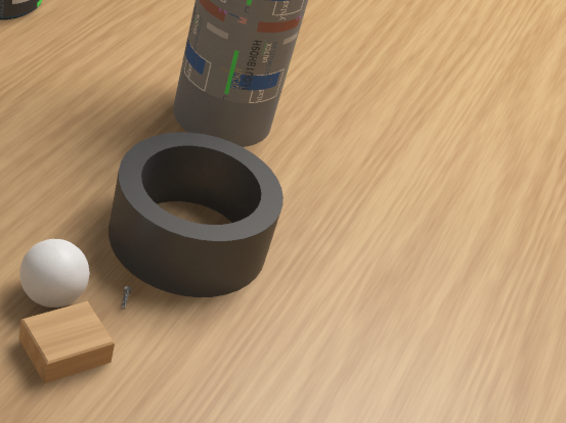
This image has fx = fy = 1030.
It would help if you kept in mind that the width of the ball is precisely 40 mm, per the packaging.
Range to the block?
approximately 588 mm

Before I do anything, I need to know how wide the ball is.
40 mm

